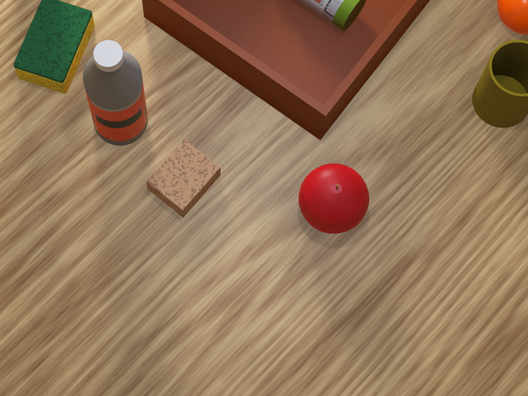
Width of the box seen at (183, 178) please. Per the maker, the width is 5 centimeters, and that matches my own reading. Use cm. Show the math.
True span = 5.0 cm, as given
Answer: 5.0 cm
